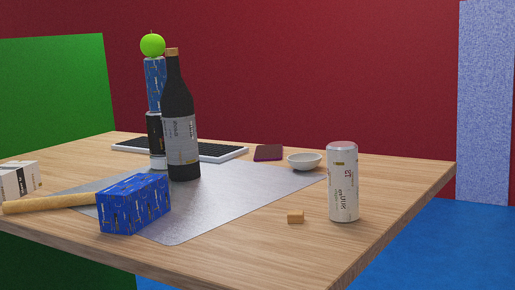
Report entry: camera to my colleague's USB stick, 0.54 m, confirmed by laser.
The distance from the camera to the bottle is 1.124 m.
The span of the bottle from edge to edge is 0.074 m.
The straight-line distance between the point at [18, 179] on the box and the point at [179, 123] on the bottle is 0.38 m.
